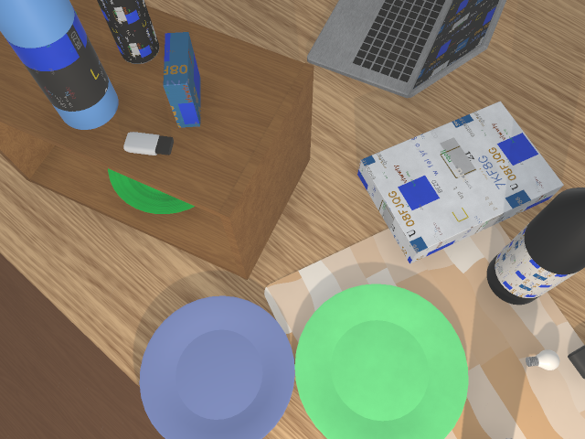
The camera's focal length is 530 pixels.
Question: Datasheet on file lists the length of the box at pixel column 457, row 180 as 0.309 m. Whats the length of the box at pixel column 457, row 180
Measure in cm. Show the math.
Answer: Physical size = 30.9 cm (given)
No estimate is needed, so the answer is 30.9 cm.
